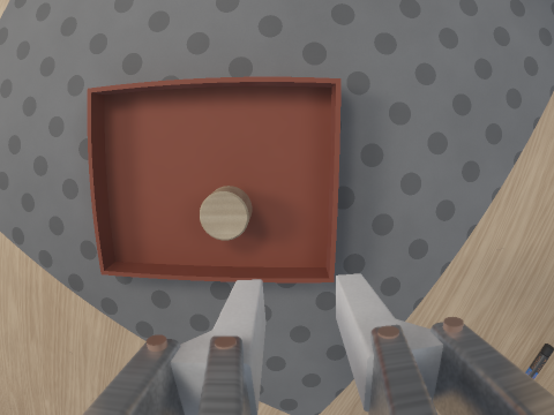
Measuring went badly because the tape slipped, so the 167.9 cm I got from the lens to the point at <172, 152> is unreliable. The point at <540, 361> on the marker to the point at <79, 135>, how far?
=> 39.3 cm.
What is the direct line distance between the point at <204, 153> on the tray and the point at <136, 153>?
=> 4.2 cm.
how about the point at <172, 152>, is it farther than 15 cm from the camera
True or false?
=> True.
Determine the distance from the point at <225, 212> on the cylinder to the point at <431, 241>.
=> 12.7 cm.
